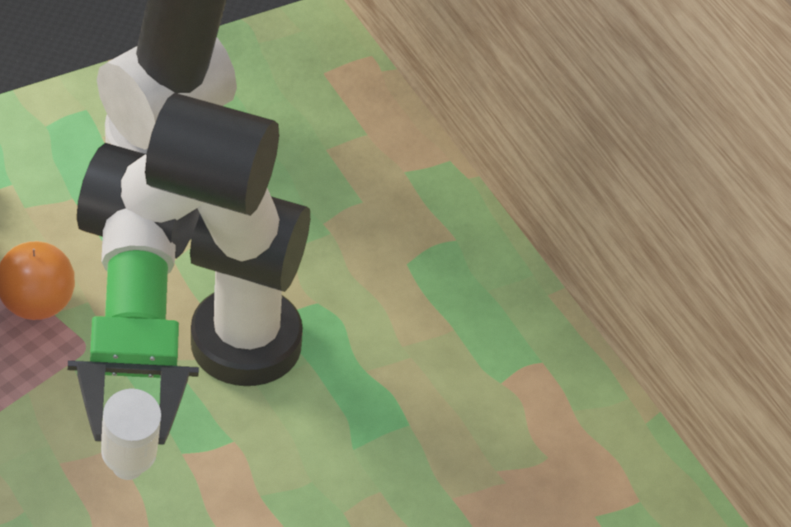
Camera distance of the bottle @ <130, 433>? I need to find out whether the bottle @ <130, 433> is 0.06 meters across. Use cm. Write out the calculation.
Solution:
True size ≈ 4.9 cm
Endpoints: (102, 432), (158, 436)
Size in the image = sqrt((158 - 102)^2 + (436 - 432)^2) = 56 px
Focal length ≈ 2440 px
Depth = focal length * true size / size in the image = 2440 * 4.9 / 56 = 213.5 cm
